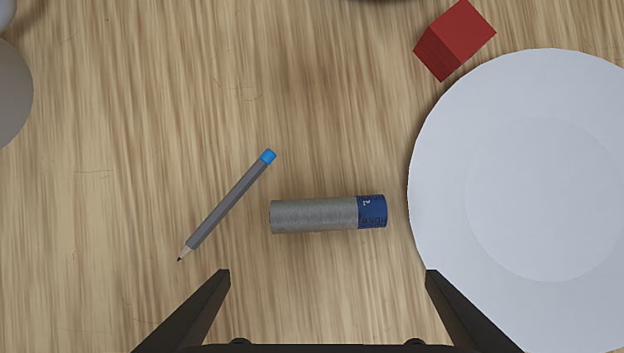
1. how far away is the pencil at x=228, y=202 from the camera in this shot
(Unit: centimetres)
About 19.6 centimetres.
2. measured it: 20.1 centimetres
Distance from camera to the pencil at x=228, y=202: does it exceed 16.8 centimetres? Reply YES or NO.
YES.
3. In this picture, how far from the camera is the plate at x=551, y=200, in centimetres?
About 20.5 centimetres.
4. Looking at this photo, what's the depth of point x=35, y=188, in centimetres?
About 21 centimetres.
